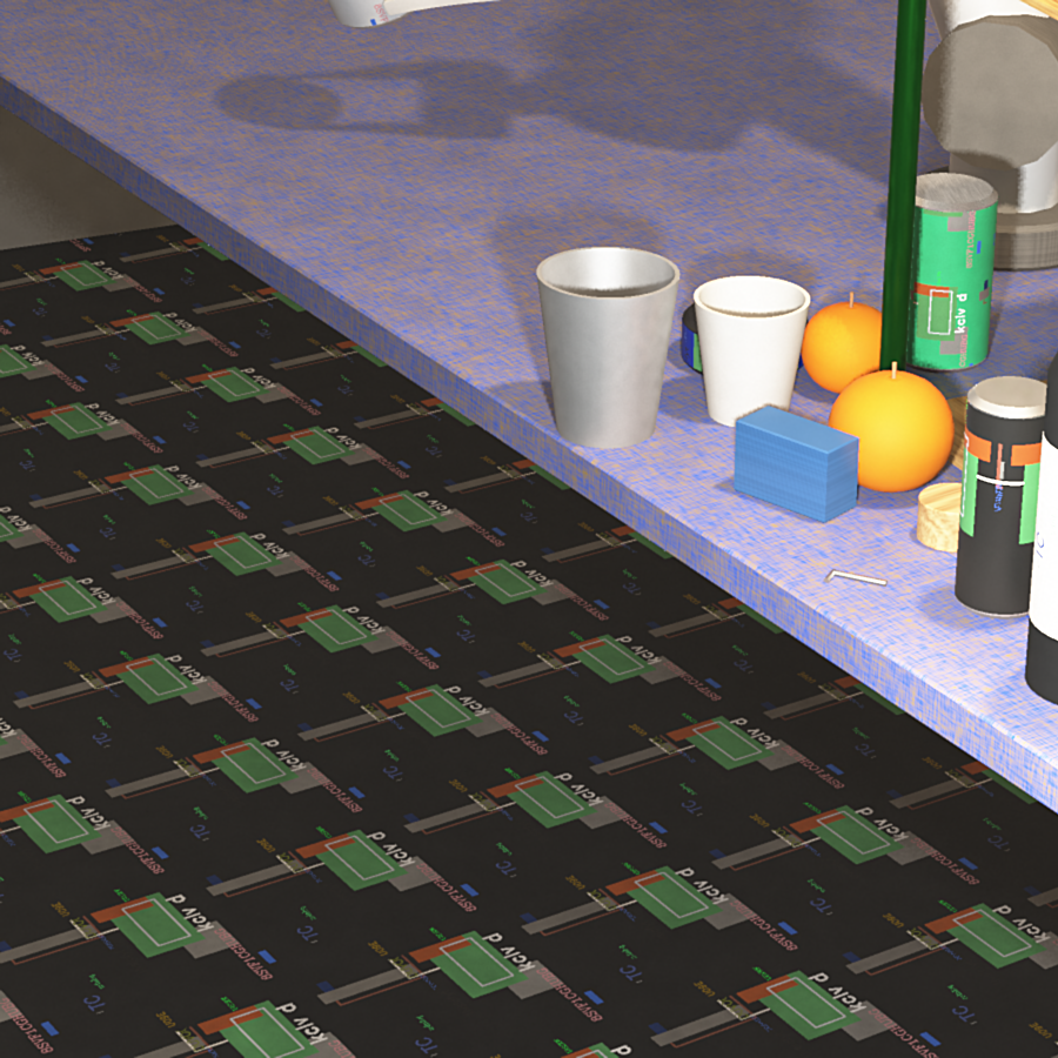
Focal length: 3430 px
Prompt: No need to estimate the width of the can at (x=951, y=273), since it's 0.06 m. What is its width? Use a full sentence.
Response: The can at (x=951, y=273) measures 0.06 m across.

